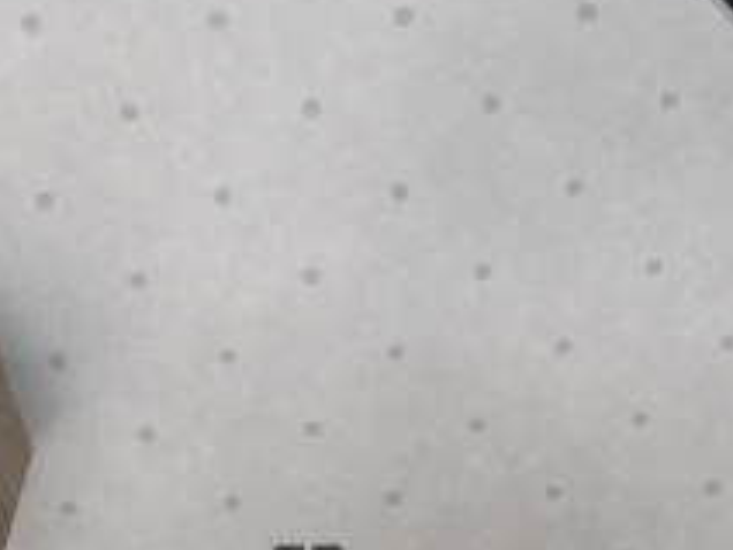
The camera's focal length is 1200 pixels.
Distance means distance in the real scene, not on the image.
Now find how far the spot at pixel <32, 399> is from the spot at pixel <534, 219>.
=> The vector from the spot at pixel <534, 219> to the spot at pixel <32, 399> has a length of 10.9 centimetres.
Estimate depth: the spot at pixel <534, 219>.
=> The spot at pixel <534, 219> has a depth from the camera of 24.4 centimetres.
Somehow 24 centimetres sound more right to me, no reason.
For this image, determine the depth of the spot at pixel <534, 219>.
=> Measured from the camera, the spot at pixel <534, 219> is 24.4 centimetres away.
